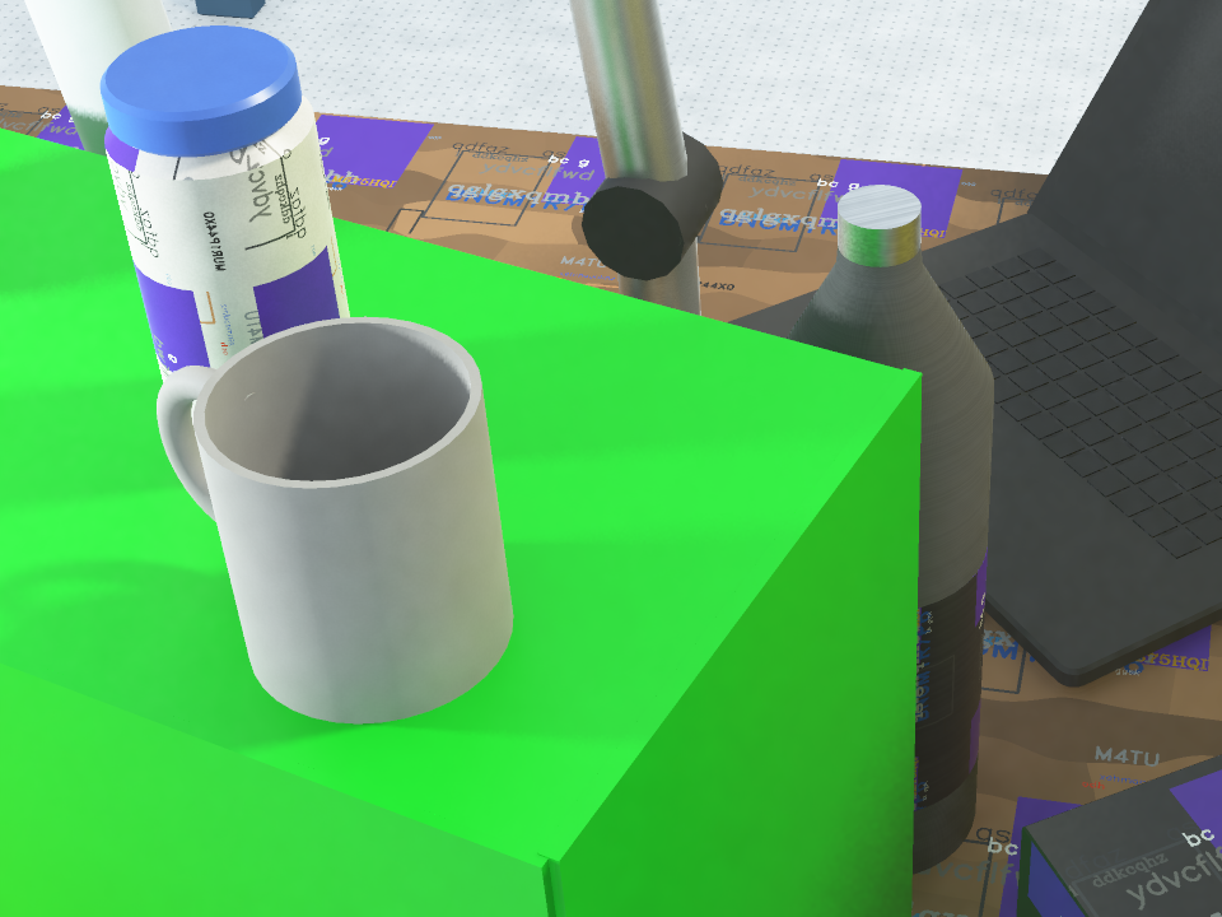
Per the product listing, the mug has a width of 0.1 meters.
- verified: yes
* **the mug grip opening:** 0.1 meters.
